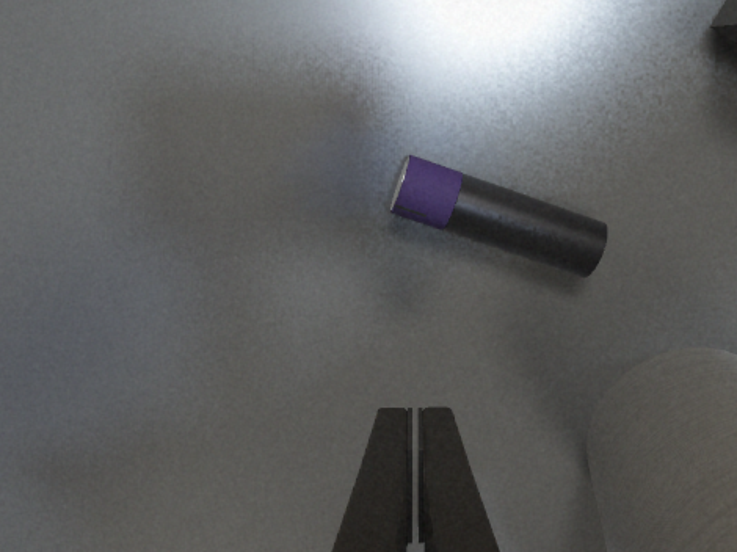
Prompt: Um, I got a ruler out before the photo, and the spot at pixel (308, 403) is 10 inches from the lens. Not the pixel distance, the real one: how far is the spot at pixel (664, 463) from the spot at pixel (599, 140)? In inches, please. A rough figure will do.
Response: Approx. 4 inches

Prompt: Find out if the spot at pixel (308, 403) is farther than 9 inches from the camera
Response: Yep

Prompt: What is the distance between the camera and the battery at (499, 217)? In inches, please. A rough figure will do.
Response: Approx. 8 inches

